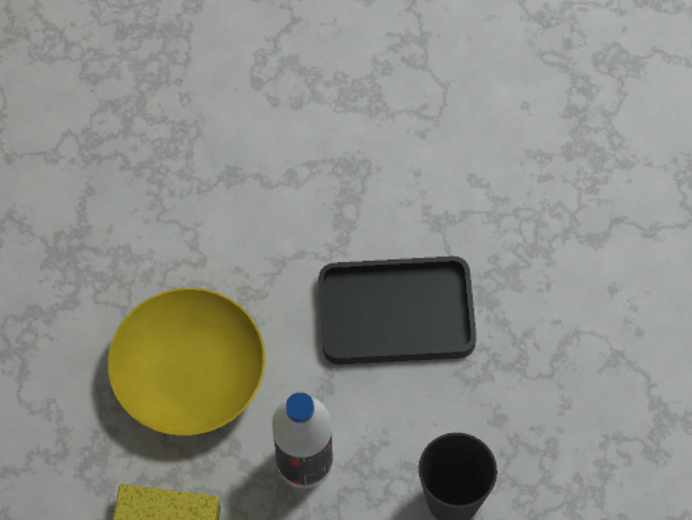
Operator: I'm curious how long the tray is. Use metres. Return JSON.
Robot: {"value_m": 0.18}
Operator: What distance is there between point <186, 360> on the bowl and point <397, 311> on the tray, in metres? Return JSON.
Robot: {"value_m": 0.26}
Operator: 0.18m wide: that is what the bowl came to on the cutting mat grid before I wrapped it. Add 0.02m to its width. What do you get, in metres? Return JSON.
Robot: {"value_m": 0.2}
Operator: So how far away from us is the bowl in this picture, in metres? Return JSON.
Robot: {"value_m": 2.1}
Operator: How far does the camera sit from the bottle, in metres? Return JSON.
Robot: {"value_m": 1.9}
